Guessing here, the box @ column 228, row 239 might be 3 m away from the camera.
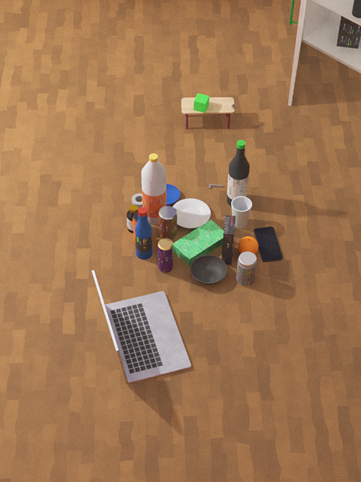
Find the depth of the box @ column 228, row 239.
3.2 m
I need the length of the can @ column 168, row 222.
0.12 m
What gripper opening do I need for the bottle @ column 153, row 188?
0.09 m
